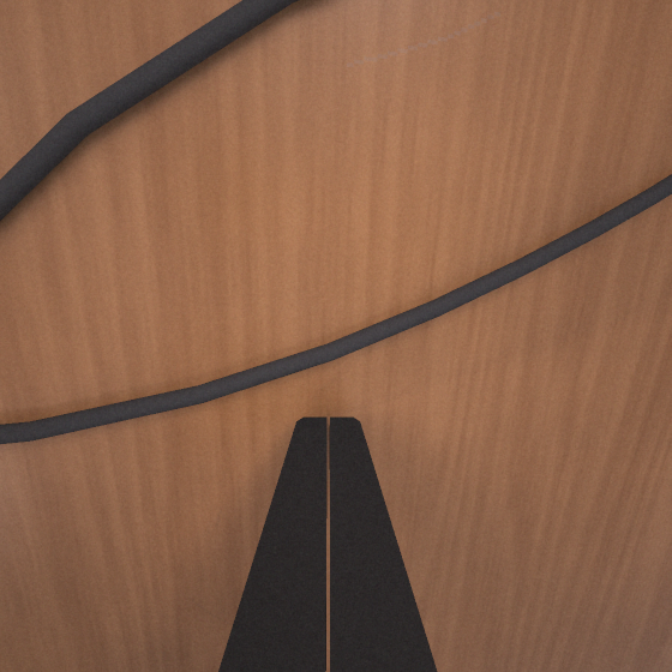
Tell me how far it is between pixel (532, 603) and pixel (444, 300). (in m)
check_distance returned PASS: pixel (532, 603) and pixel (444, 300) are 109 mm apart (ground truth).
0.109 metres
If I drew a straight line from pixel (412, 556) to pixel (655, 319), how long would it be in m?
about 0.089 metres
